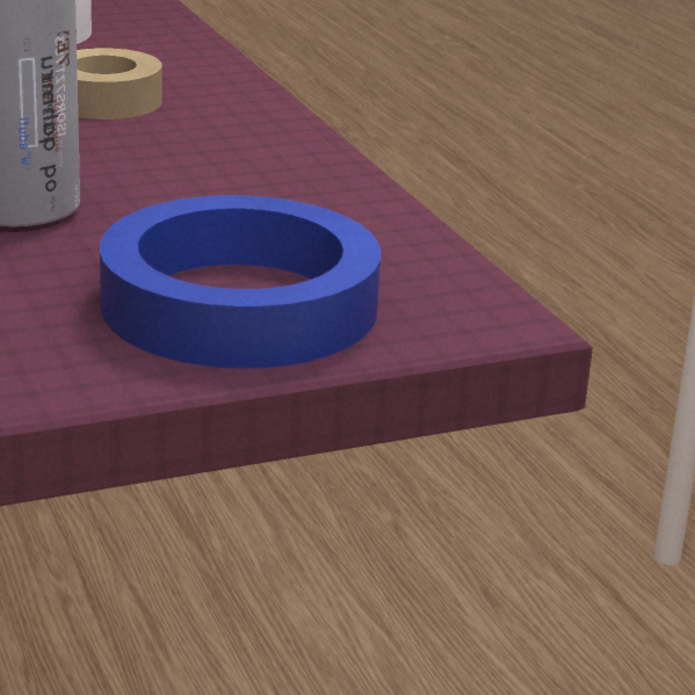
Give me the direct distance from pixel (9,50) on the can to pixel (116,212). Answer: About 9.1 cm apart.
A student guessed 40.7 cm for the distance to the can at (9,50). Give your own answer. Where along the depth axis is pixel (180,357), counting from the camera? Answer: The camera is 57.6 cm from pixel (180,357).
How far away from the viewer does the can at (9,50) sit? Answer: The depth is 63.6 cm.
